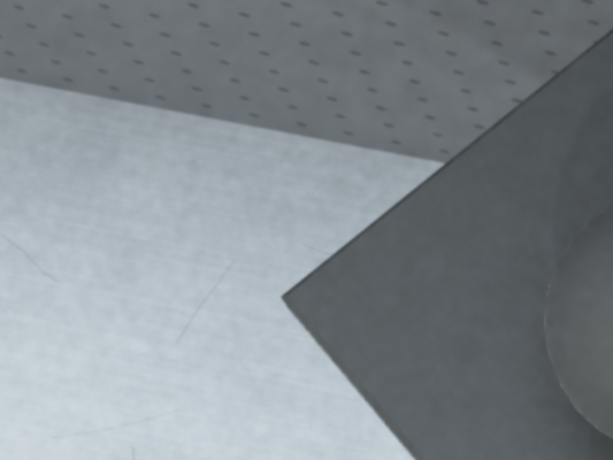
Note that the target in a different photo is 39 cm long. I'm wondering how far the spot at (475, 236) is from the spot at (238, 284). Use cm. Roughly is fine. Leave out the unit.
23
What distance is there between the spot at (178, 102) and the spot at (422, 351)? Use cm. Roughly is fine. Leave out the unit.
25
